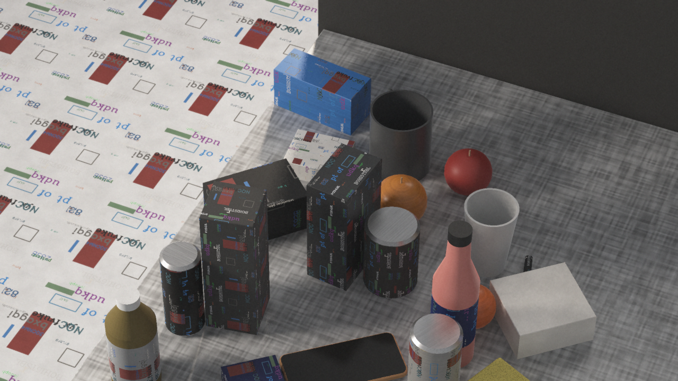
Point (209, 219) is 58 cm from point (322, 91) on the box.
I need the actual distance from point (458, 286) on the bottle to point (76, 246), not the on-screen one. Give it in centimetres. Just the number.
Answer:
211
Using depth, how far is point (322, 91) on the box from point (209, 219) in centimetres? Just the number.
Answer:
58
